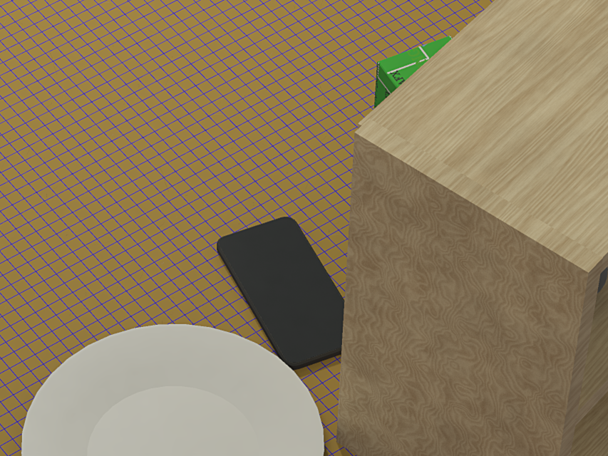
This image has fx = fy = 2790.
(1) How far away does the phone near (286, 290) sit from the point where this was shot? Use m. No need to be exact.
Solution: ~2.2 metres.
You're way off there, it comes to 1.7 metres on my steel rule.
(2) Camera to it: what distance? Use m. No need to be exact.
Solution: 1.7 metres.
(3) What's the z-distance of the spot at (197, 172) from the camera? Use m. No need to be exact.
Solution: ~1.8 metres.
